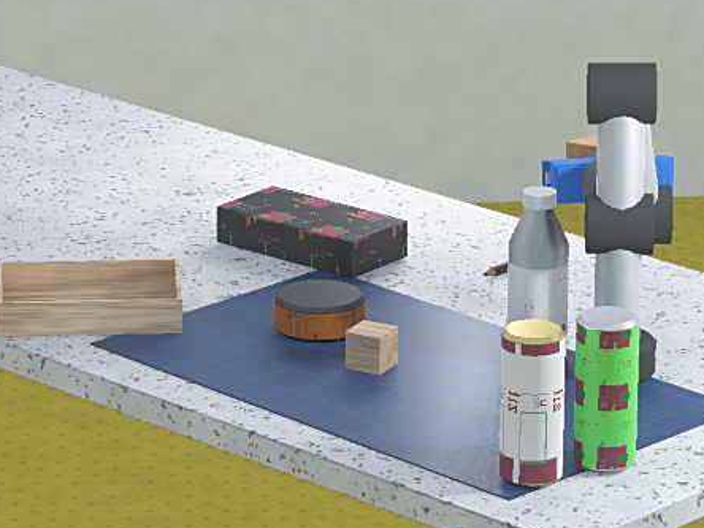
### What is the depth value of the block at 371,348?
around 364 cm

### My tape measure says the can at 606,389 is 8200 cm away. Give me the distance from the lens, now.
It looks closer to 339 cm, so I'd double-check that 8200 cm.

